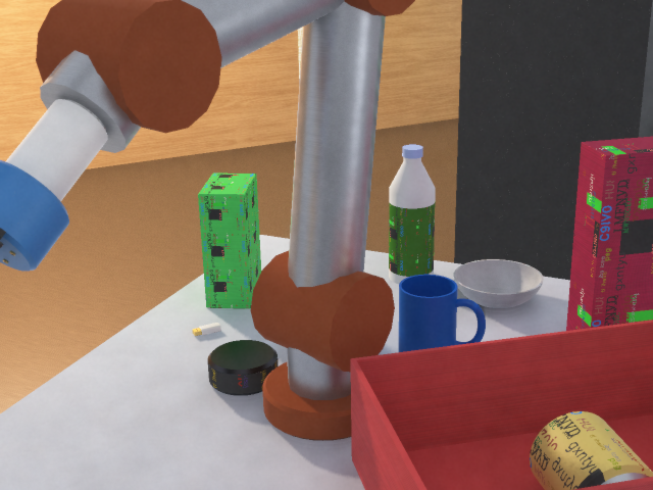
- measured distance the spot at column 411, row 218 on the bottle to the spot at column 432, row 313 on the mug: 26 cm
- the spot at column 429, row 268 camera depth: 141 cm
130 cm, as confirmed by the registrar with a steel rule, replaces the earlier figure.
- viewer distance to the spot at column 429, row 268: 130 cm
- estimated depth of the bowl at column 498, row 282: 128 cm
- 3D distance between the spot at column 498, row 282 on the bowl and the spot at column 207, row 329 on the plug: 40 cm
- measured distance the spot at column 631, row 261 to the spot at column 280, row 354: 41 cm
